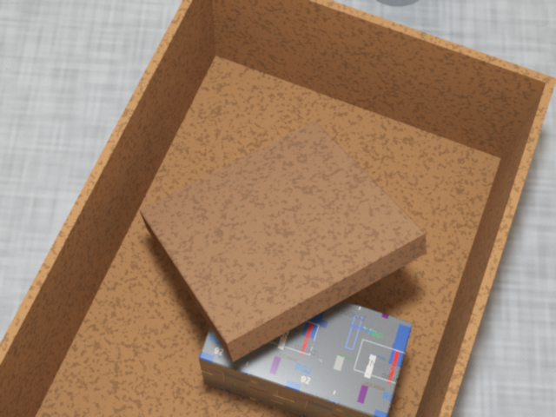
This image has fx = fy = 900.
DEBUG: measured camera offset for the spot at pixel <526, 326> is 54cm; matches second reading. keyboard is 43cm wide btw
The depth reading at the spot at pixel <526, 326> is 54cm.
